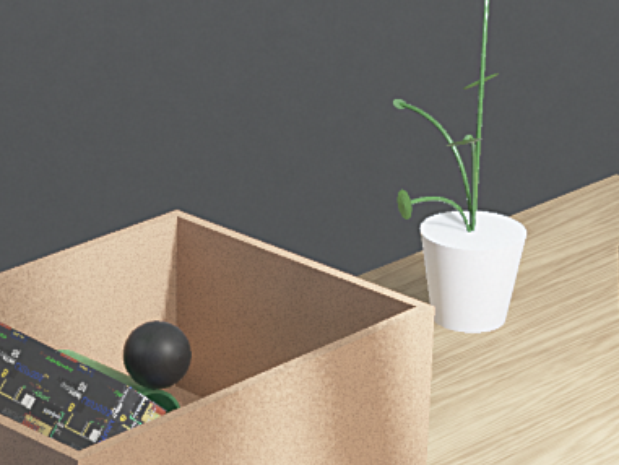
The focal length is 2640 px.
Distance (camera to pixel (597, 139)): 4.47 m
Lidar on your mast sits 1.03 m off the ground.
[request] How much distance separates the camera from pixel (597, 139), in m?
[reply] 4.47 m
